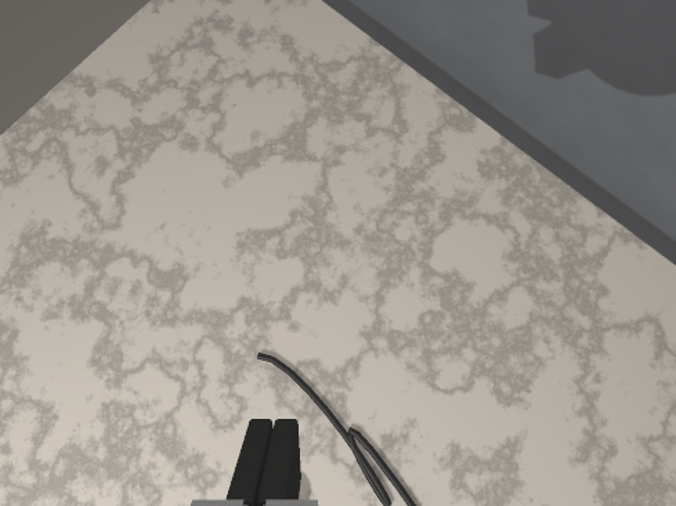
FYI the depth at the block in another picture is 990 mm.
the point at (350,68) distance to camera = 497 mm
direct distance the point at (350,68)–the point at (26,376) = 451 mm
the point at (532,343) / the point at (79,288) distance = 442 mm
